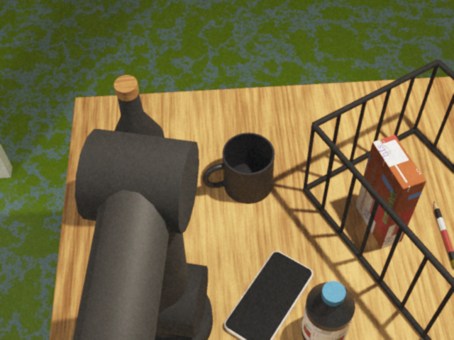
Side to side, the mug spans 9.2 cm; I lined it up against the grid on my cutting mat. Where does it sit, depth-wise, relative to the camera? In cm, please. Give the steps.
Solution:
Actual size = 9.2 cm (as stated)
Edges: (222, 154), (272, 180)
Size in the image = √((272 - 222)² + (180 - 154)²) = 56 px
Focal length ≈ 650 px
Depth = focal length × actual size / size in the image = 650 × 9.2 / 56 = 106.8 cm
